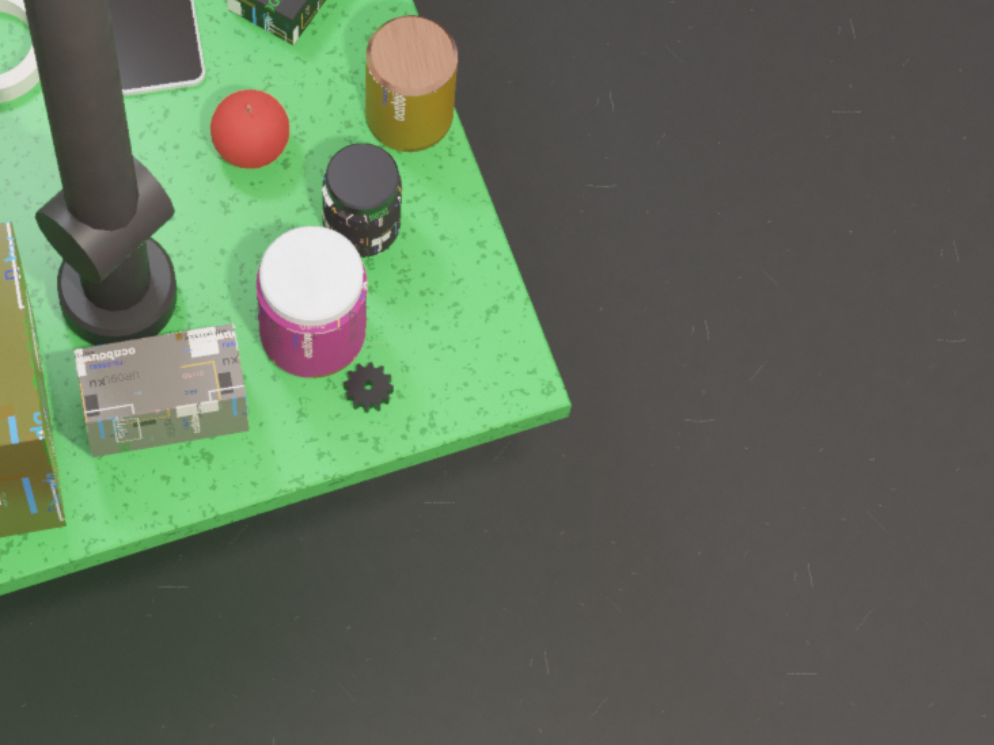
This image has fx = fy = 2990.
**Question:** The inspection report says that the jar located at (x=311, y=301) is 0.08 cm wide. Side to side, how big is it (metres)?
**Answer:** That 0.08 cm doesn't fit this picture. I'd estimate 0.08m.

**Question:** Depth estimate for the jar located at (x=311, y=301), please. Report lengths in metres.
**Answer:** about 2.3m

